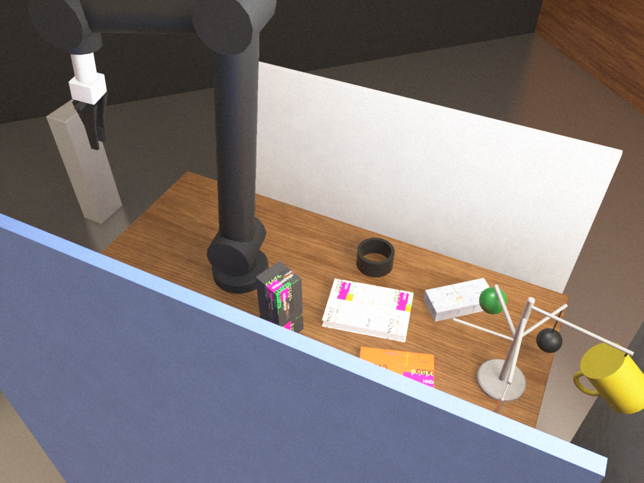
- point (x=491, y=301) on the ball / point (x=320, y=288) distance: 42.5 cm
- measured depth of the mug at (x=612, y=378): 99.2 cm
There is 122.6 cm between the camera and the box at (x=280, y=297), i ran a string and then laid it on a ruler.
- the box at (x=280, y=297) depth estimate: 122.6 cm
